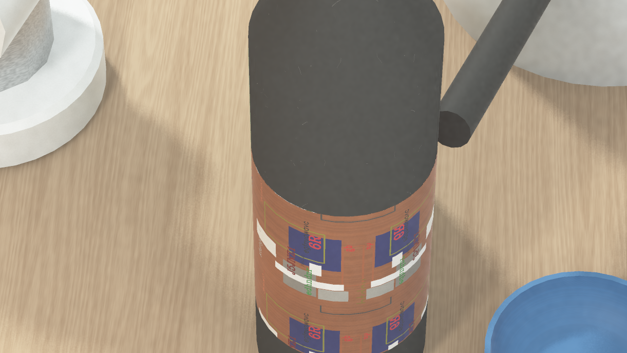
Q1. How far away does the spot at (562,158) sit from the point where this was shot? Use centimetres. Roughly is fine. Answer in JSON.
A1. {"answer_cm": 135}

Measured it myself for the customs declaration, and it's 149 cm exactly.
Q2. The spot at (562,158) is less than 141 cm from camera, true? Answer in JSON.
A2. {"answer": false}

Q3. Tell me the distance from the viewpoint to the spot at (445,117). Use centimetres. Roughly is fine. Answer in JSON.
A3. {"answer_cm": 130}

